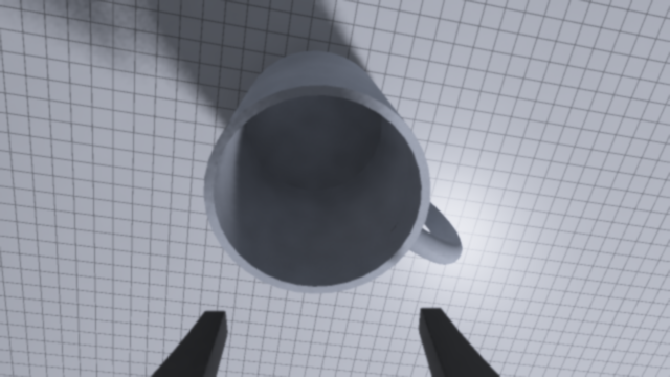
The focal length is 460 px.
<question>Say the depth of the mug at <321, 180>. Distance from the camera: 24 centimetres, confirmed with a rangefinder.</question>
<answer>24 centimetres</answer>
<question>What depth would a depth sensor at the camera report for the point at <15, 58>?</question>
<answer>Around 21.3 centimetres</answer>
